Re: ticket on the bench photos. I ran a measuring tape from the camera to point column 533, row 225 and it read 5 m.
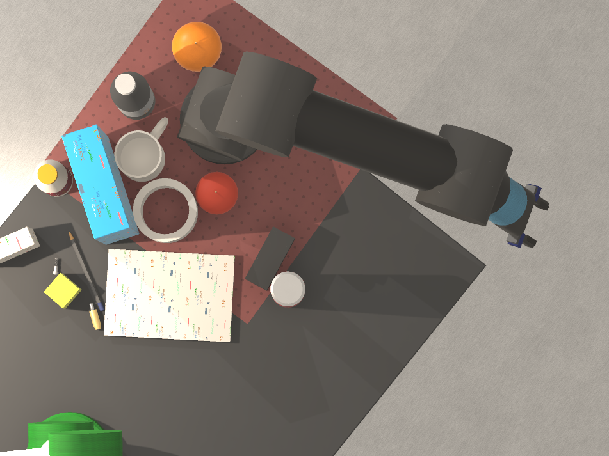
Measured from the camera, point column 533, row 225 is 5 m away.
